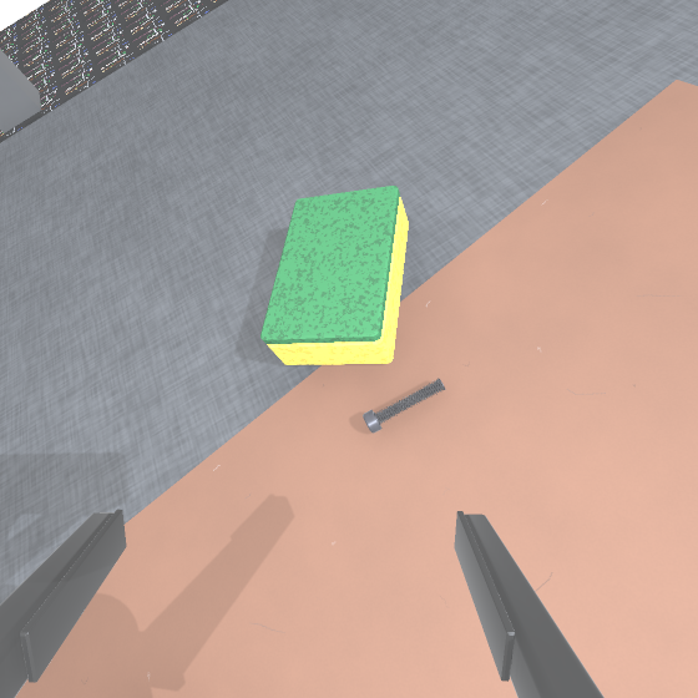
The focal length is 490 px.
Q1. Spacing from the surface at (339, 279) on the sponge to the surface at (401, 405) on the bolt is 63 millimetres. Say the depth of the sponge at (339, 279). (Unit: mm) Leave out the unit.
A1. 219

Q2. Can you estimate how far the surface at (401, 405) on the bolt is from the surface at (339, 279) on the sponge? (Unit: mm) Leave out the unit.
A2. 63

